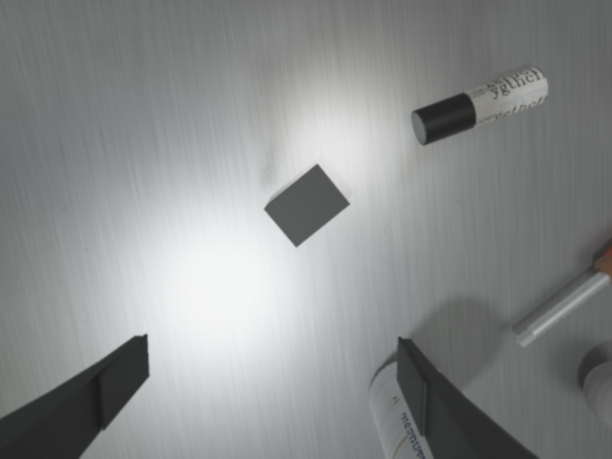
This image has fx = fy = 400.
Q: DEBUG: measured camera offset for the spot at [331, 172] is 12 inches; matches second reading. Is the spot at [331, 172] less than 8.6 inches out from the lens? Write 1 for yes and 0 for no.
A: 0
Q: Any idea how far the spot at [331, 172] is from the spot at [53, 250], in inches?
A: 8.9 inches
